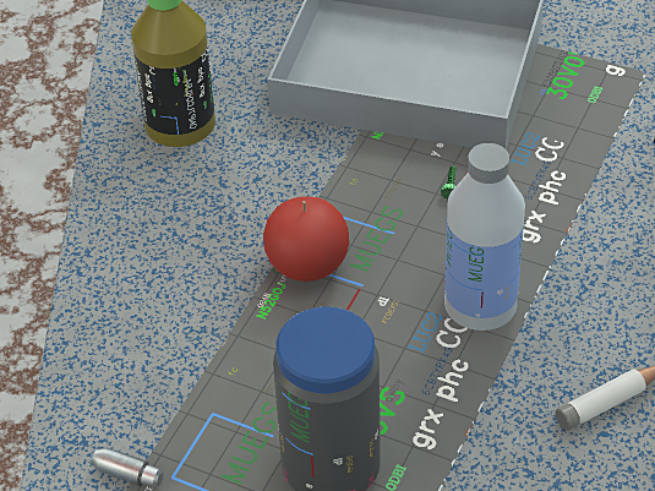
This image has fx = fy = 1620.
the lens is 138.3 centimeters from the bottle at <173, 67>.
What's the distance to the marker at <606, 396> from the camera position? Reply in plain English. 122.6 centimeters from the camera.
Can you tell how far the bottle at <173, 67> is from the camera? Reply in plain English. 138.3 centimeters from the camera.
